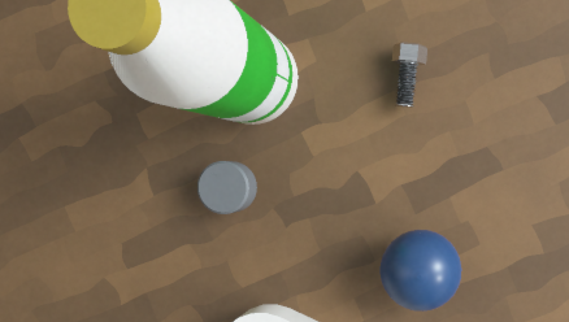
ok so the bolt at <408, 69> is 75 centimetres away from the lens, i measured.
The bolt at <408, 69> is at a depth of 75 centimetres.
